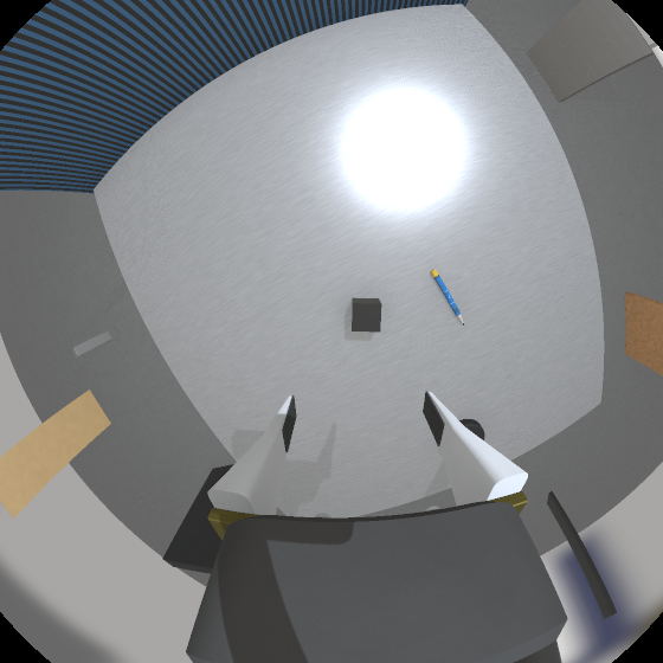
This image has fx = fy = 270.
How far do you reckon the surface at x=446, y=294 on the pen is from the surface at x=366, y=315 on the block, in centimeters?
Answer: 13
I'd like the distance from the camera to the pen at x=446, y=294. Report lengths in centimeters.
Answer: 37.5
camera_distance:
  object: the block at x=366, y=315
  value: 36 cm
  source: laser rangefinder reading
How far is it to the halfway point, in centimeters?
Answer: 18
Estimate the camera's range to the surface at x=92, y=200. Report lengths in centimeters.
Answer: 111.3
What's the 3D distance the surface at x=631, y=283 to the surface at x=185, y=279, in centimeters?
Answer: 238.9
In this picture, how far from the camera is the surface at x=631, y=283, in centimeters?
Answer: 99.6
